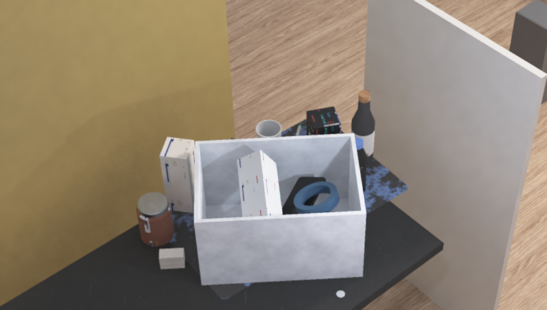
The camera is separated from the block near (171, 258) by 8ft.
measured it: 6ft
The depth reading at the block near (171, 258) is 6ft.
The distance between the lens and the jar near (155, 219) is 6ft.
